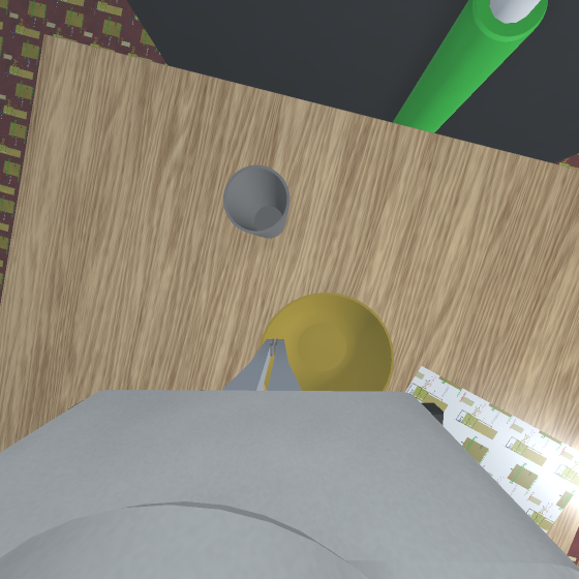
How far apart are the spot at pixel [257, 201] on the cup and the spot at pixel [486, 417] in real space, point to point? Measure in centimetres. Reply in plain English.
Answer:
My estimate is 45.6 cm.
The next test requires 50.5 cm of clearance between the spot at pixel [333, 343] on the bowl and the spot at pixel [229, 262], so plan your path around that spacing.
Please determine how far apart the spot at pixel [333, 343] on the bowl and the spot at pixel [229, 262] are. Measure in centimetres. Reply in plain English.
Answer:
About 19.6 cm.
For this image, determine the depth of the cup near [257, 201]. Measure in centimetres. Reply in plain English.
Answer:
That's 29.7 cm.
